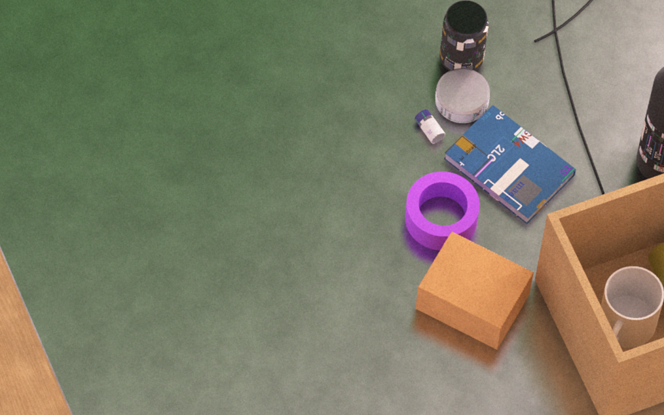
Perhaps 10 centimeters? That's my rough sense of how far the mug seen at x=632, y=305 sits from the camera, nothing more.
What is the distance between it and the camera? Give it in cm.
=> It's 504 centimeters away.
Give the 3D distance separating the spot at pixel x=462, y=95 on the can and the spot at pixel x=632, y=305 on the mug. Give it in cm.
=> Roughly 43 centimeters.
